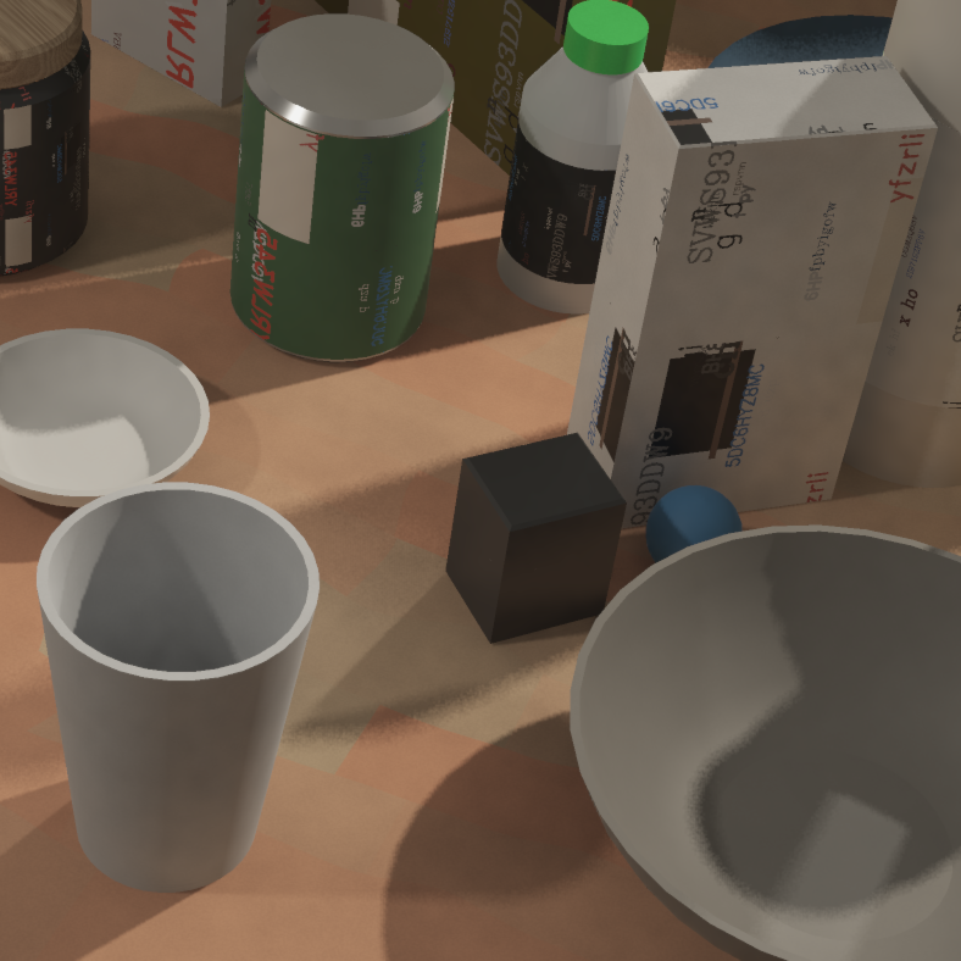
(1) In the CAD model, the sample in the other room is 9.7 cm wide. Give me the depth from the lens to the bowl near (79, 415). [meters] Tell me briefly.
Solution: About 0.891 meters from the camera.
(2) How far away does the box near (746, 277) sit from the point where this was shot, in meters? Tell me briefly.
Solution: About 0.836 meters from the camera.
